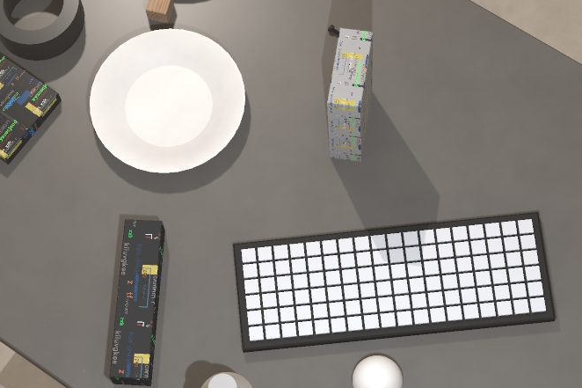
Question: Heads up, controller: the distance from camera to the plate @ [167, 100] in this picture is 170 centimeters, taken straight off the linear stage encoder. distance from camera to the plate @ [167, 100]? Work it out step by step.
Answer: Distance from the camera ≈ 170.0 cm (given)
So the depth is 170.0 cm.
